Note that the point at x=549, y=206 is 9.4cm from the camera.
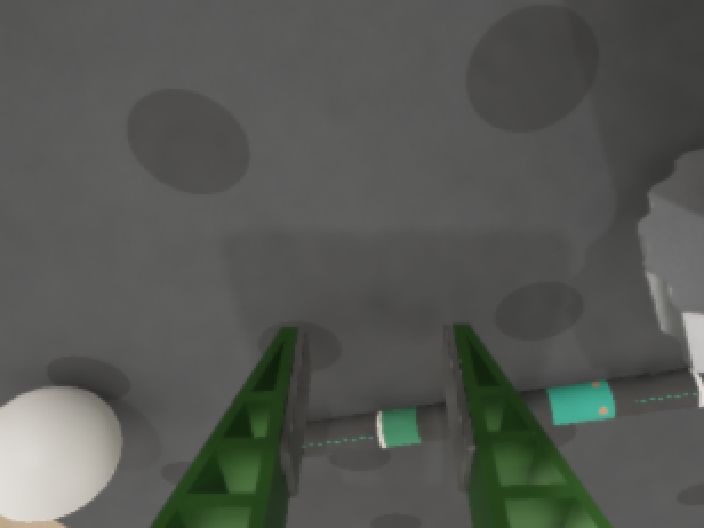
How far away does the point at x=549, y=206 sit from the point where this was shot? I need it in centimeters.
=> That's 9.4cm.
